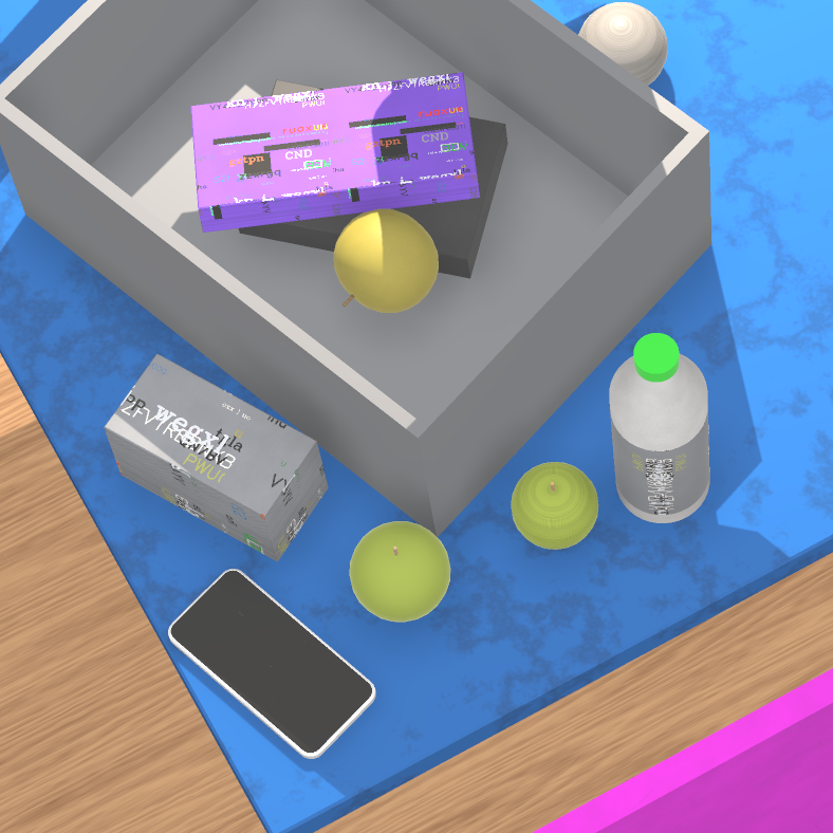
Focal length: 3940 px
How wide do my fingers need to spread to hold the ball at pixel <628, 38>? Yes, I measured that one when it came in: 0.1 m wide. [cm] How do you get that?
Real size: about 10.0 cm (your figure)
There's nothing to calculate: the width is 10.0 cm.
